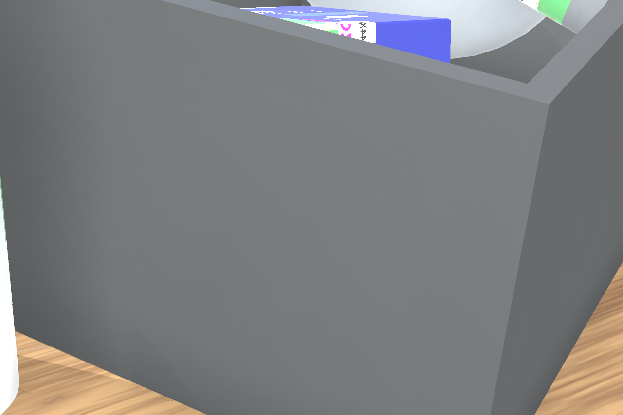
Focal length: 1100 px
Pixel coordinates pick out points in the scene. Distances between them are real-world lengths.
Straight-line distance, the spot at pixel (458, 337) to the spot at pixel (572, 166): 7 centimeters.
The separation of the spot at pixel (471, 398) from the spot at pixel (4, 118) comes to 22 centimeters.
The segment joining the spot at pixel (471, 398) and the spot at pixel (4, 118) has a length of 22 centimeters.
